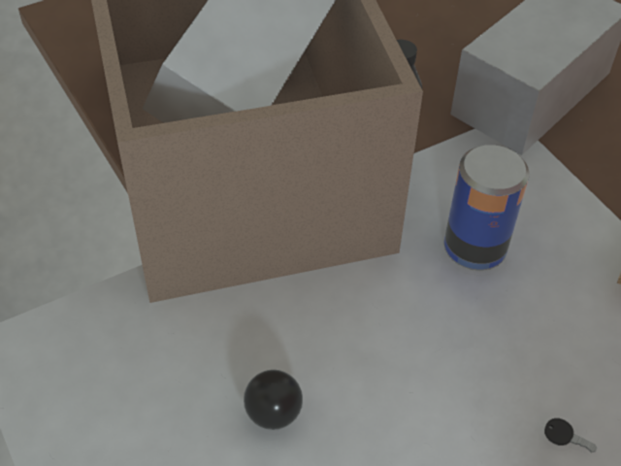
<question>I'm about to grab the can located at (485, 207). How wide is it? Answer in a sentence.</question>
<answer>The can located at (485, 207) has a width of 64 millimetres.</answer>
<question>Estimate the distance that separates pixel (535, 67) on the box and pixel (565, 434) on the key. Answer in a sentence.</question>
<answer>Going straight from pixel (535, 67) on the box to pixel (565, 434) on the key covers 403 millimetres.</answer>
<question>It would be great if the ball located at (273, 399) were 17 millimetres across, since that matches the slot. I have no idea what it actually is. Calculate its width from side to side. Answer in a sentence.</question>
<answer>The width across the ball located at (273, 399) works out to 50 millimetres.</answer>
